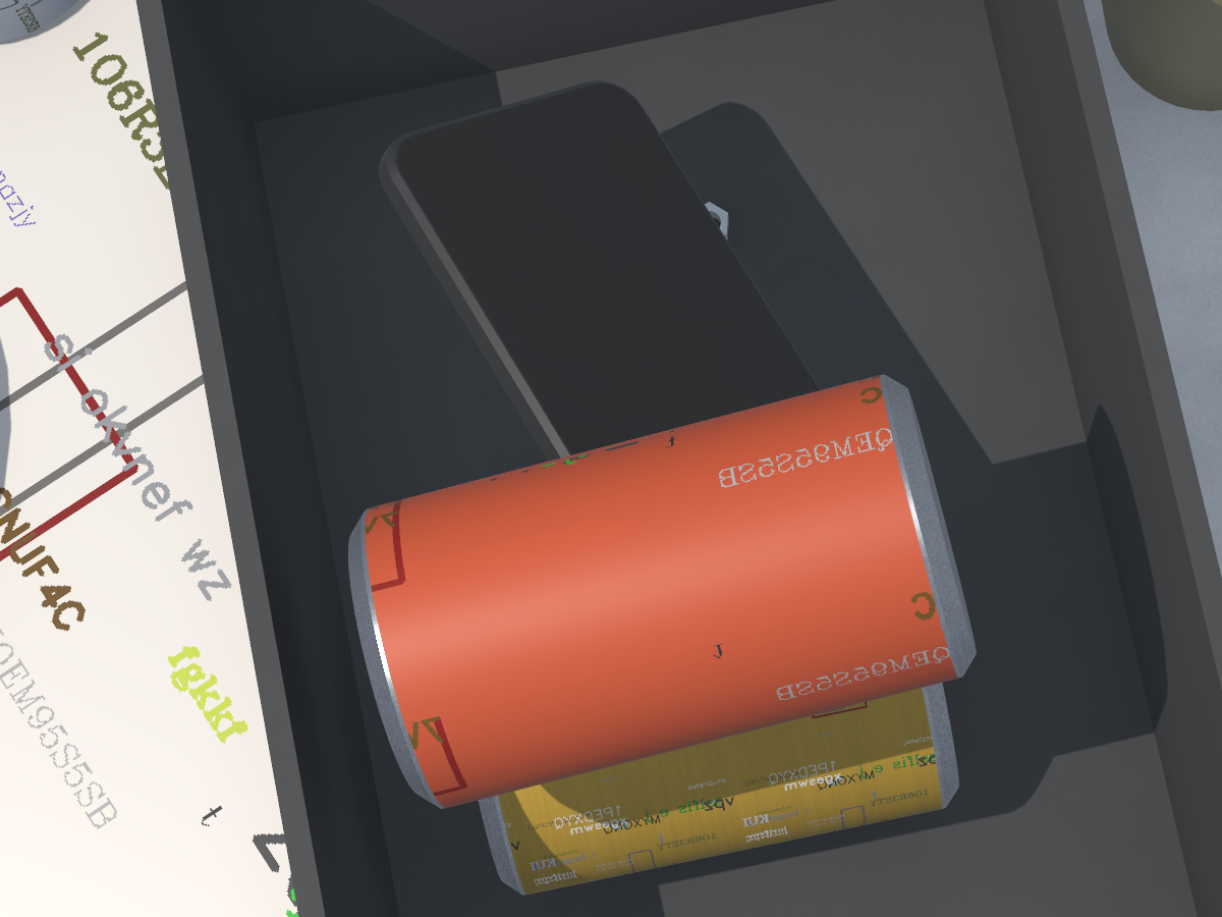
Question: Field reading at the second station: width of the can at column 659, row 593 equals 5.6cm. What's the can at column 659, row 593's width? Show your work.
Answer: Real size ≈ 5.6 cm (given)
There's nothing to calculate: the width is 5.6 cm.
